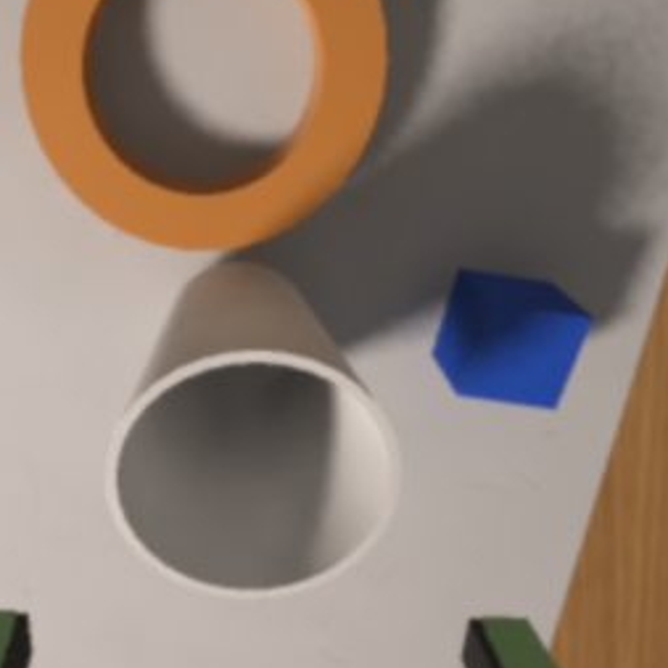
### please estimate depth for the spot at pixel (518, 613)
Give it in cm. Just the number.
38.3

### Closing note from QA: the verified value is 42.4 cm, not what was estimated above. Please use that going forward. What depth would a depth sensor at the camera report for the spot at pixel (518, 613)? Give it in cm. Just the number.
42.4

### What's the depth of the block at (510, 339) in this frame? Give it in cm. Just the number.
31.1

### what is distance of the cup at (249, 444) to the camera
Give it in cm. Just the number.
30.8

